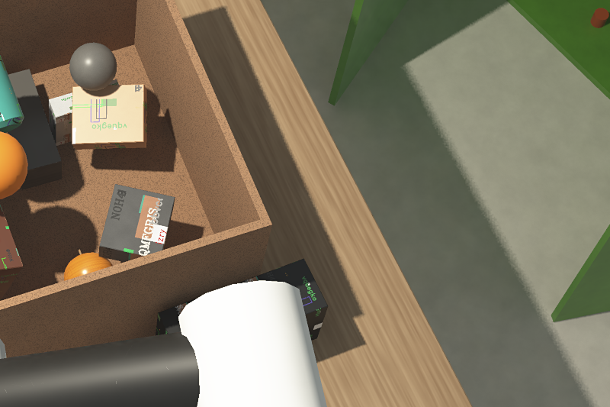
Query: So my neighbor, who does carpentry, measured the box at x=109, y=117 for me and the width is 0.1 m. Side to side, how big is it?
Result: 0.1 m.
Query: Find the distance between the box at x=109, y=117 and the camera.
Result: 2.3 m.
